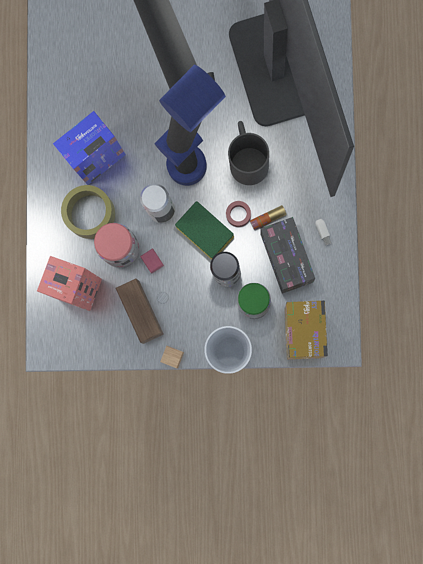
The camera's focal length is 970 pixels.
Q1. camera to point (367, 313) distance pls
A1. 2.56m.

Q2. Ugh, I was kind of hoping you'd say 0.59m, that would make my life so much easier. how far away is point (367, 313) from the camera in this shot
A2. 2.56m.

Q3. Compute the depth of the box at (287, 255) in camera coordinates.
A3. 1.81m.

